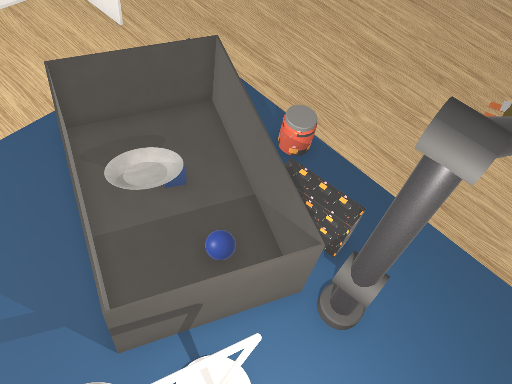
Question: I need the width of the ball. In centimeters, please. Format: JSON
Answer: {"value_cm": 6.4}

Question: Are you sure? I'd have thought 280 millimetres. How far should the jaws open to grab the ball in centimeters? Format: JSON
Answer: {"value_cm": 6.4}

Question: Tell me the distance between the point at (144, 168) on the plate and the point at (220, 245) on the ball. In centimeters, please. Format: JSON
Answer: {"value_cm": 27}

